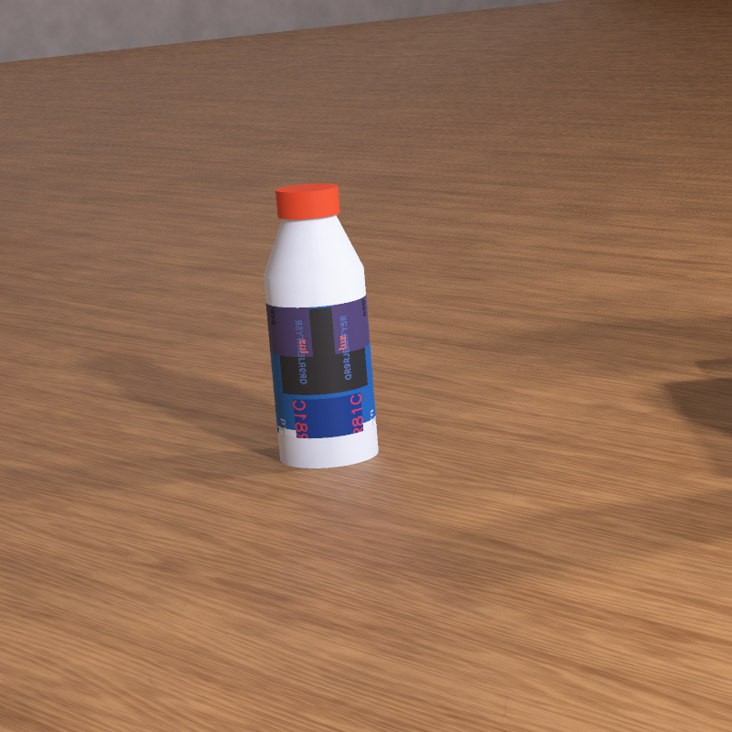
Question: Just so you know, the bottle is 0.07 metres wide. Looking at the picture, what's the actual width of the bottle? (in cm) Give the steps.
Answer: True size = 7.0 cm (as stated)
So the width is 7.0 cm.
